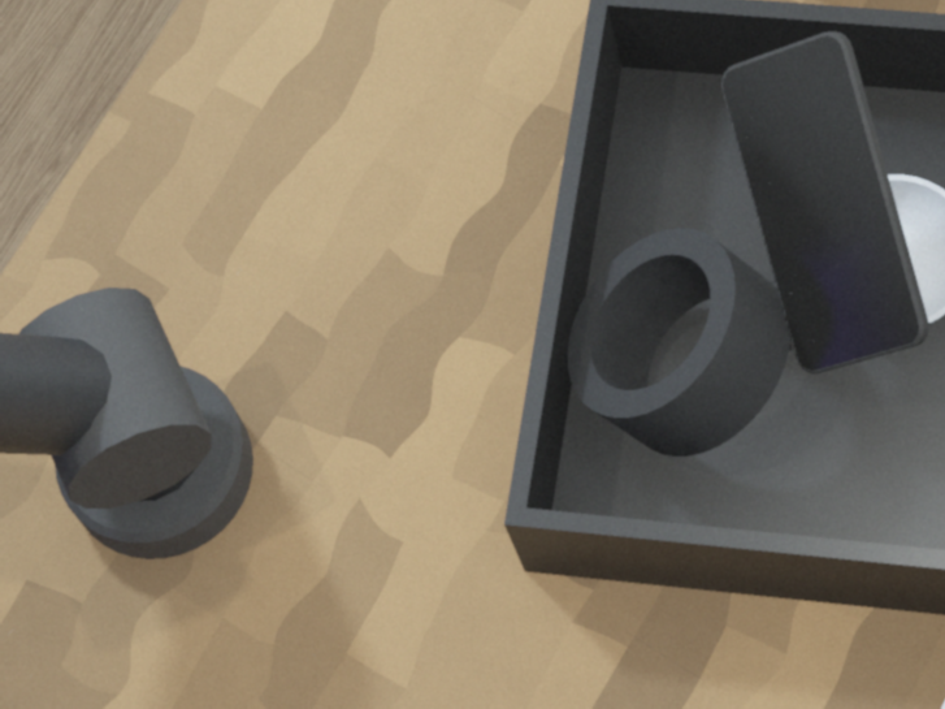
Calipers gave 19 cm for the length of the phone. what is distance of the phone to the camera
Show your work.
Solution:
True span ~ 19.0 cm, as given
Edge pixels: (781, 49), (868, 359)
Span in pixels = sqrt((868 - 781)**2 + (359 - 49)**2) = 322 px
Focal length ~ 3200 px
Distance = focal length * true span / span in pixels = 3200 * 19.0 / 322 = 188.8 cm
